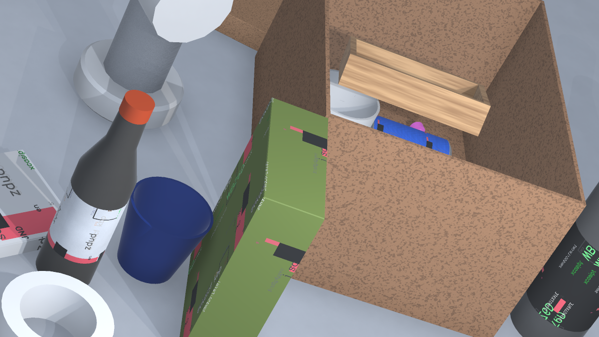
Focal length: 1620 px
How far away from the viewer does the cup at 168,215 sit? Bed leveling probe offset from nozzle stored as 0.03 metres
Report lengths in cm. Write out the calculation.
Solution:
Real size ~ 7.8 cm
Edges: (125, 215), (195, 247)
Size in pixels = sqrt((195 - 125)**2 + (247 - 215)**2) = 77 px
Depth = focal length * real size / size in pixels = 1620 * 7.8 / 77 = 164.1 cm
